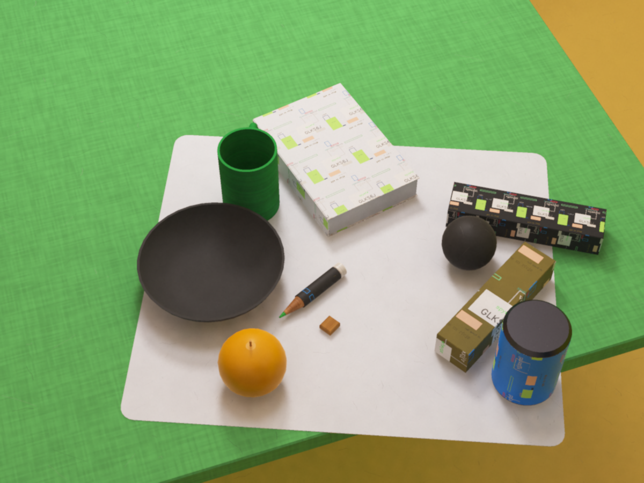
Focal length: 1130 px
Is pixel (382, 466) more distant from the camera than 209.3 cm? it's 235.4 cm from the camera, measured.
yep
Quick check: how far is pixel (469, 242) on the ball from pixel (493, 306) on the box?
roughly 9.9 cm
